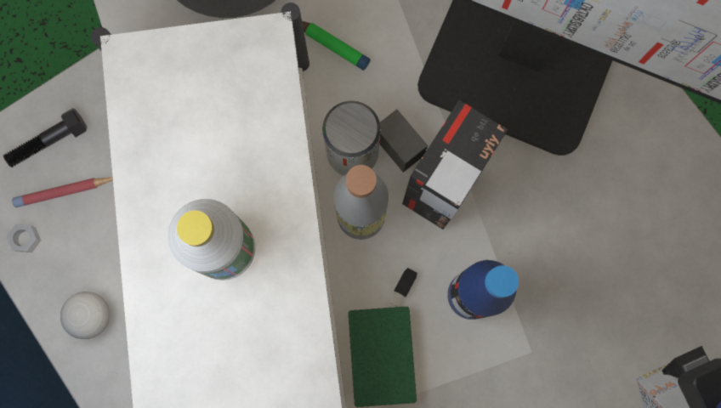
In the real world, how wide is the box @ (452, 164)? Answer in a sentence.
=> The box @ (452, 164) has a width of 6 cm.
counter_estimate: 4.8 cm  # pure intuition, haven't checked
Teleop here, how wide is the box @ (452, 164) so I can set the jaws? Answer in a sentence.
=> Measured across, the box @ (452, 164) comes to 6 cm.
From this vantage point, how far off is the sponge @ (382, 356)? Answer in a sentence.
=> In camera coordinates, the sponge @ (382, 356) has a depth of 98.1 cm.
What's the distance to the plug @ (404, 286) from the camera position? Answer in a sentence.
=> The range from the camera to the plug @ (404, 286) is 101.4 cm.
